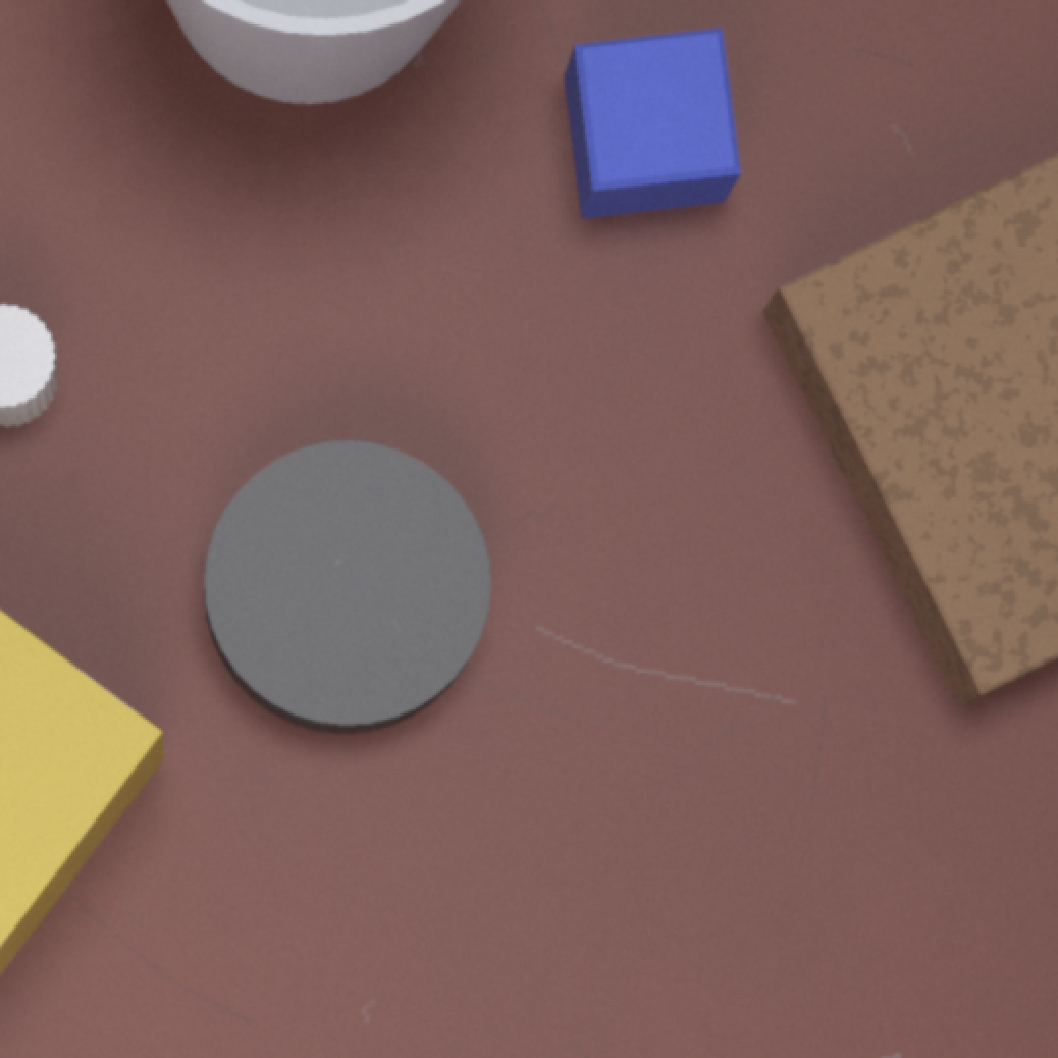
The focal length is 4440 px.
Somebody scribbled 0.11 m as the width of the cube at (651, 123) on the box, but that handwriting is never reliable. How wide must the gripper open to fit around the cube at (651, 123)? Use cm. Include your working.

Distance from the camera ~ 88.9 cm
Edges: (571, 132), (733, 113)
Size in the image = sqrt((733 - 571)**2 + (132 - 113)**2) = 163 px
Physical size = distance from the camera * size in the image / focal length = 88.9 * 163 / 4440 = 3.3 cm
